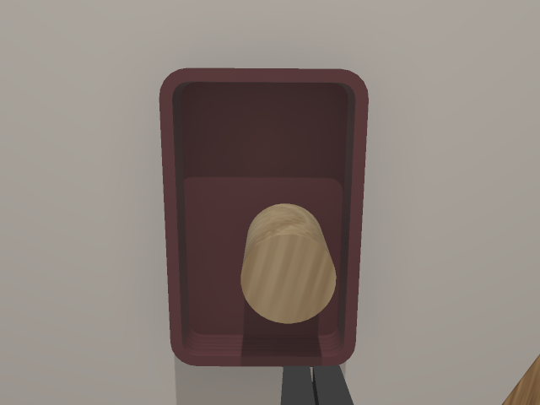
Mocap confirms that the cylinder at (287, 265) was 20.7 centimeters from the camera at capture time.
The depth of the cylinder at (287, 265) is 20.7 centimeters.
